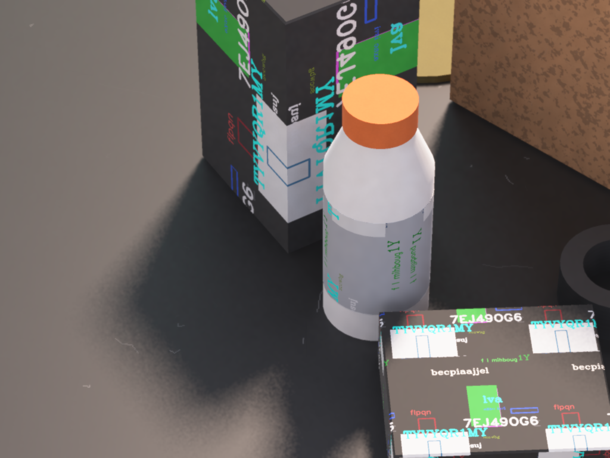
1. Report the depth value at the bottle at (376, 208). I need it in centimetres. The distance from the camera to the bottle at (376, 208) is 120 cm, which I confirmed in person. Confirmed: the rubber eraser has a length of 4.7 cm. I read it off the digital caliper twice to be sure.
120 cm
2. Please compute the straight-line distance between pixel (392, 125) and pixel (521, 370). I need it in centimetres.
14.3 cm
